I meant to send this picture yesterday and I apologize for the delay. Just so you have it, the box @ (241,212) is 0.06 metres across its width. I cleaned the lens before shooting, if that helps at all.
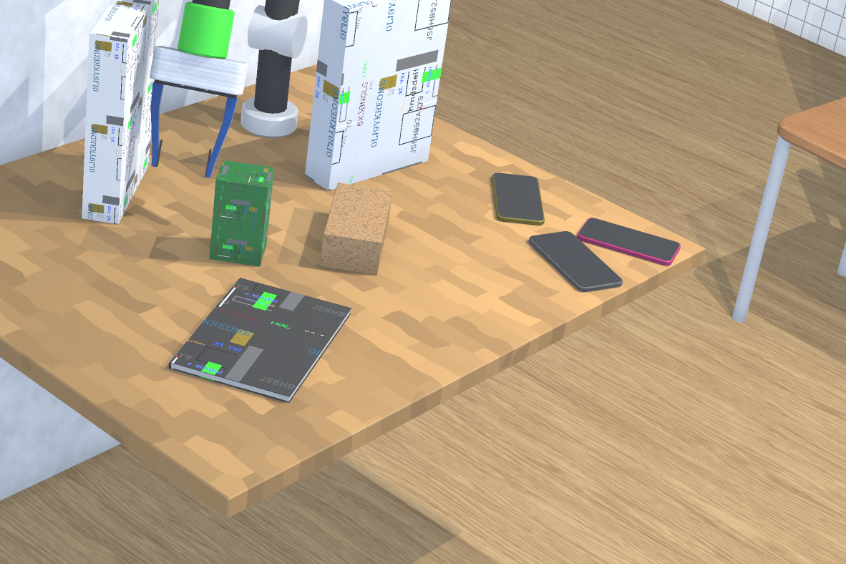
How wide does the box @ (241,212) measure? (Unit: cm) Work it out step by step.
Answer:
Actual size = 6.0 cm (your figure)
There's nothing to calculate: the width is 6.0 cm.
